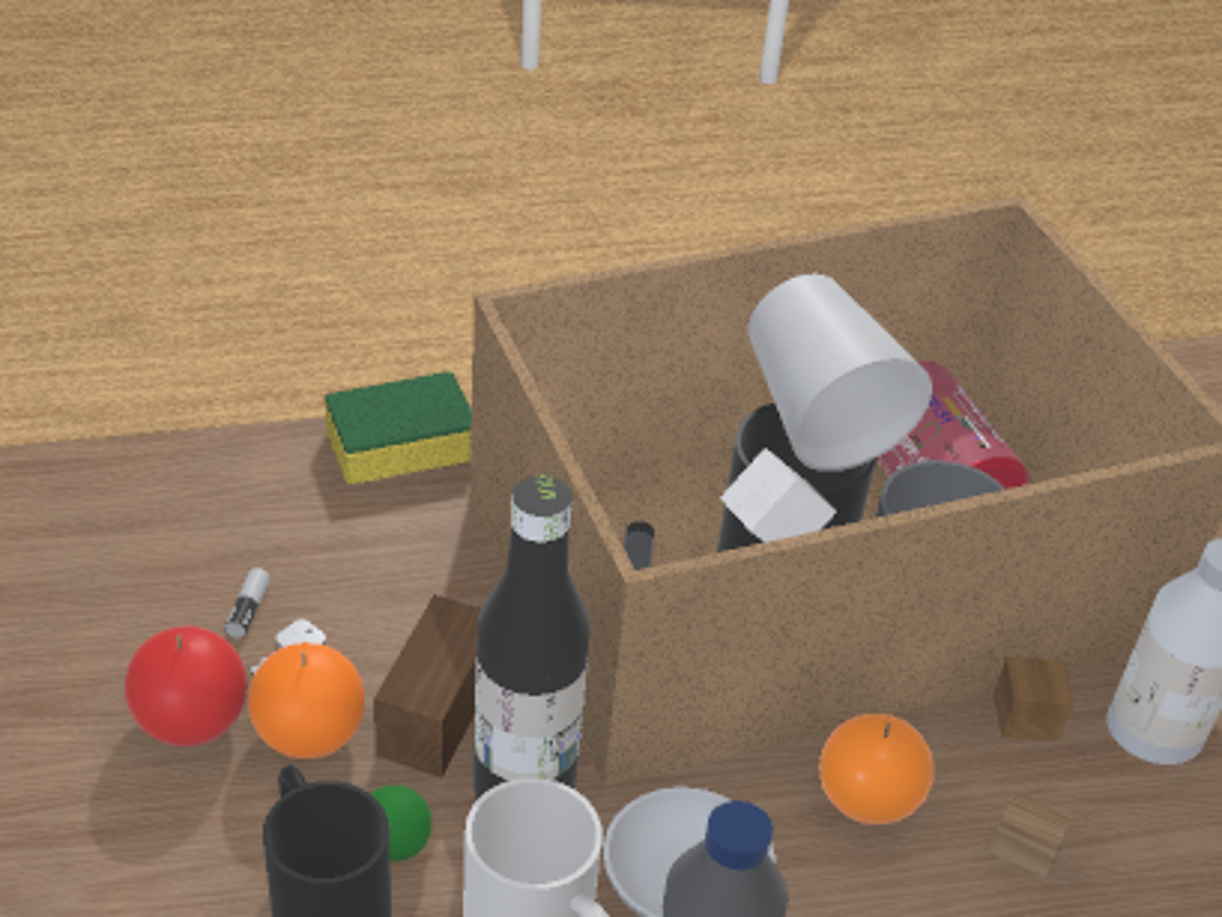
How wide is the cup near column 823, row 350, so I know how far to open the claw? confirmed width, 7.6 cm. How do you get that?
Physical span ≈ 7.6 cm (from the question)
So the width is 7.6 cm.
